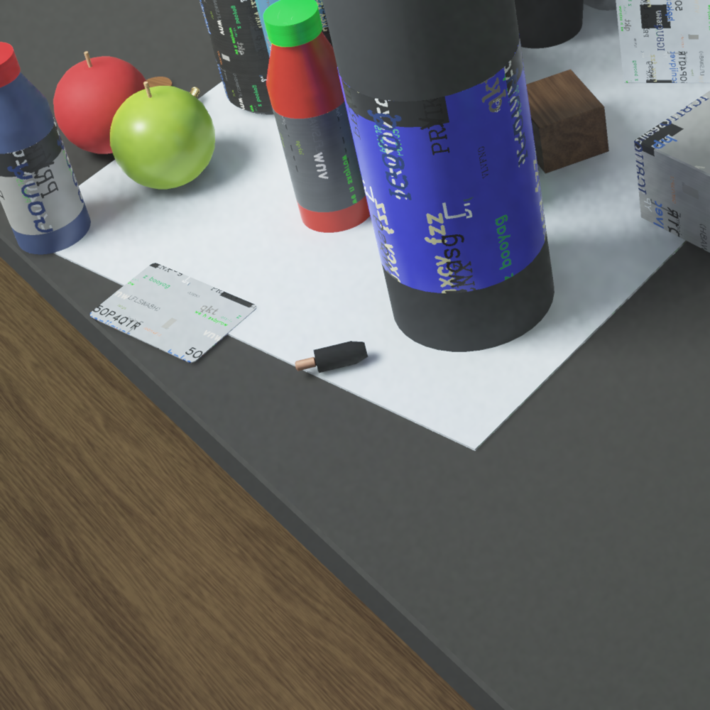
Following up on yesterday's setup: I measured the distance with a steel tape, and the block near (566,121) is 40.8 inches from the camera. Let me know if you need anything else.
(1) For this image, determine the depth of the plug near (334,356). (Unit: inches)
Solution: 37.1 inches.
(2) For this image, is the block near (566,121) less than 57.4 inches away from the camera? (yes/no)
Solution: Yes.
